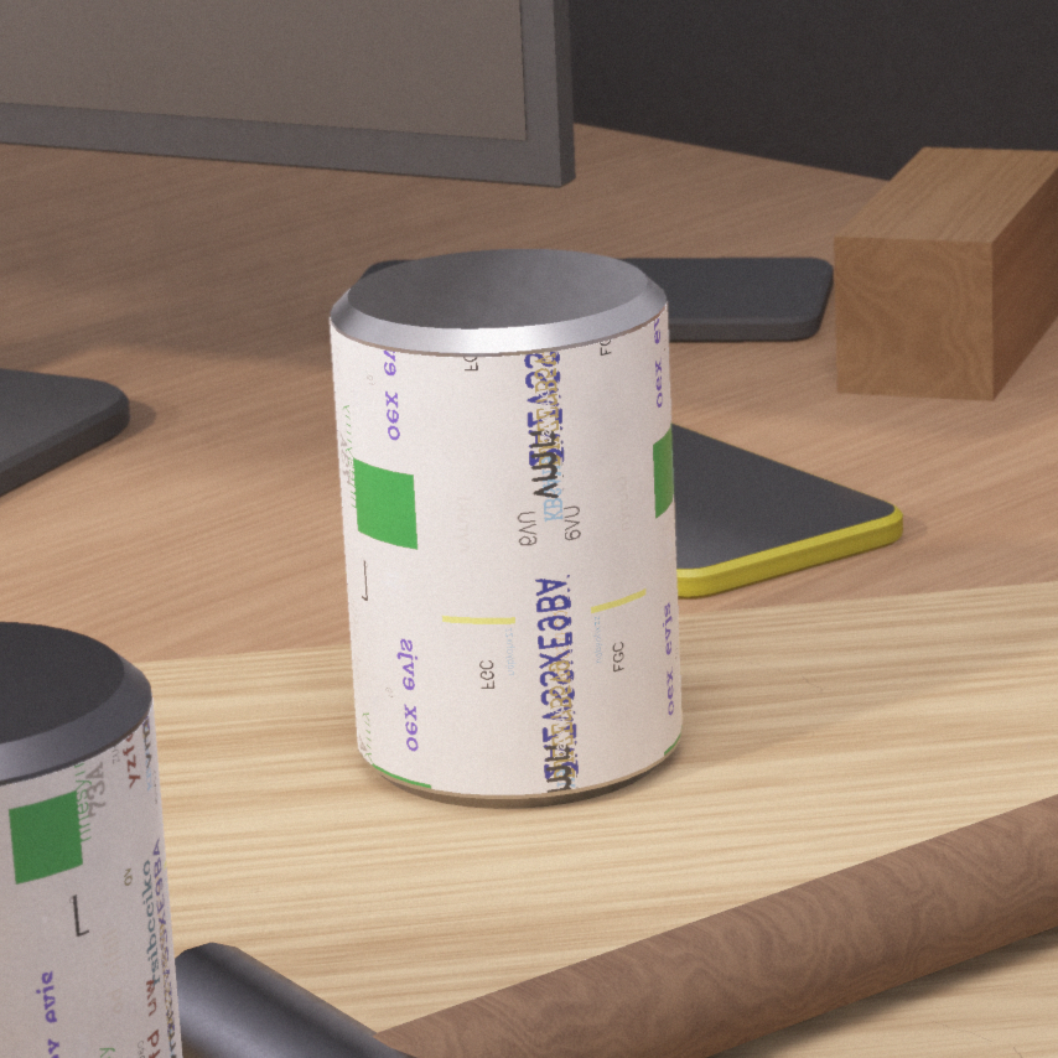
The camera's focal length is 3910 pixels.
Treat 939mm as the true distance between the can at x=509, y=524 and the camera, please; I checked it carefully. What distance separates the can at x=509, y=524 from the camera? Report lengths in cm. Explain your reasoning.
Depth = 93.9 cm (given)
No estimate is needed, so the answer is 93.9 cm.
